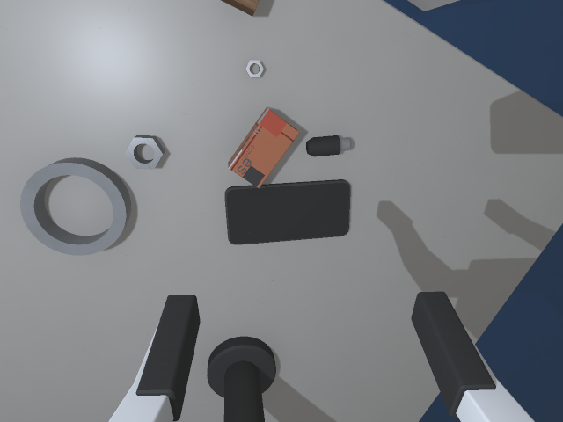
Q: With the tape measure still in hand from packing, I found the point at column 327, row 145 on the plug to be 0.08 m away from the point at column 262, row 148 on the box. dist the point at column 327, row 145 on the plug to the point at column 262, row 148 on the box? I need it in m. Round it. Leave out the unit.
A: 0.08
